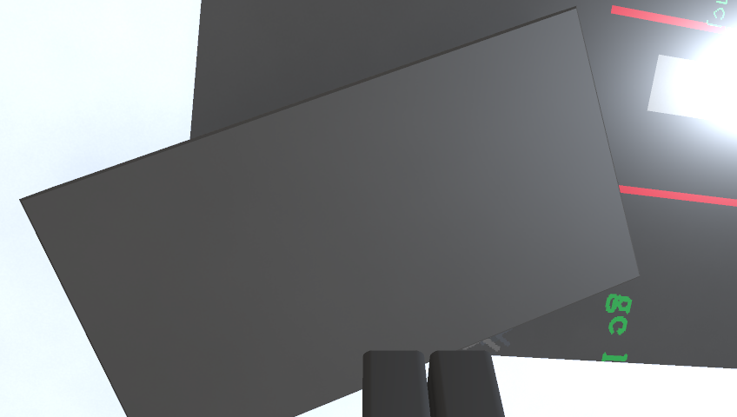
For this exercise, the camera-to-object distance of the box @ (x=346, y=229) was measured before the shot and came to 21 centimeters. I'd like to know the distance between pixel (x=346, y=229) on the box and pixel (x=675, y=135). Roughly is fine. 17 centimeters.
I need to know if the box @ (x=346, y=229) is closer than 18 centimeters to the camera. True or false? False.
